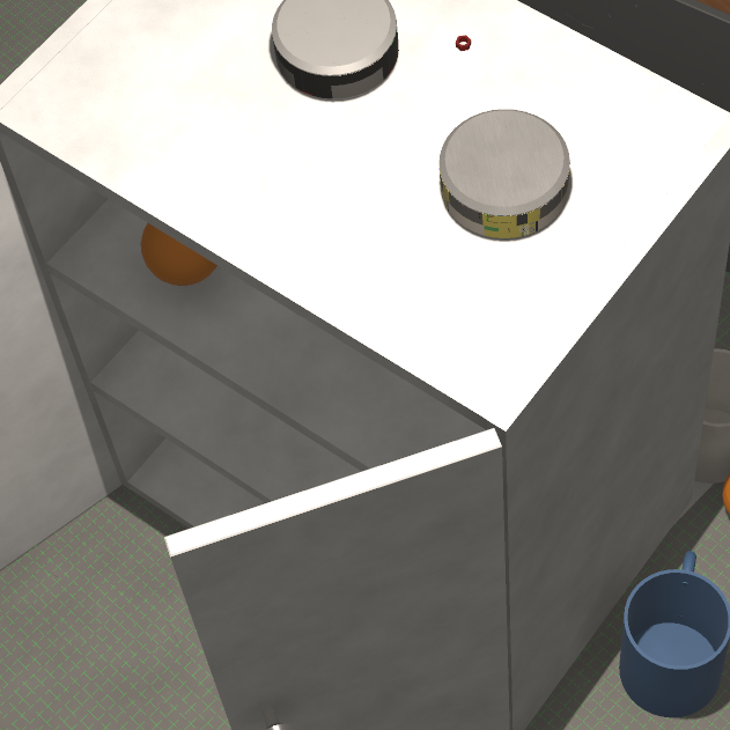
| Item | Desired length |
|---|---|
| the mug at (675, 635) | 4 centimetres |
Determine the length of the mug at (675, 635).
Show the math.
Depth ≈ 173.1 cm
Endpoints: (668, 716), (684, 558)
Size in pixels = √((684 - 668)² + (716 - 558)²) = 159 px
Focal length ≈ 2060 px
Physical size = depth × size in pixels / focal length = 173.1 × 159 / 2060 = 13.4 cm
